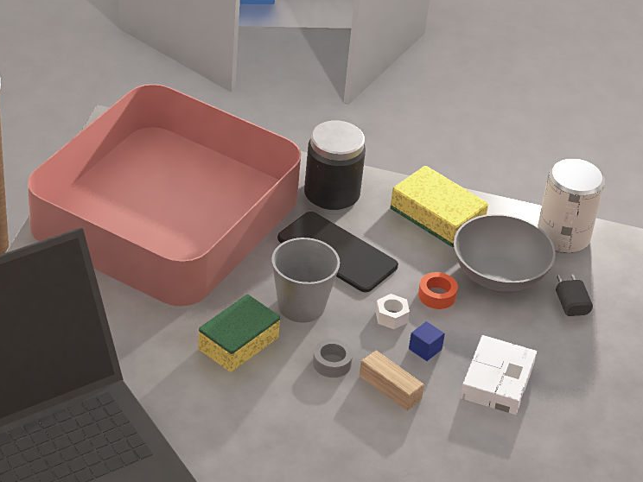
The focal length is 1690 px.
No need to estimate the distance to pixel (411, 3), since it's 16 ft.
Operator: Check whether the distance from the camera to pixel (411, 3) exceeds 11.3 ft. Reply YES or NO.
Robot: YES
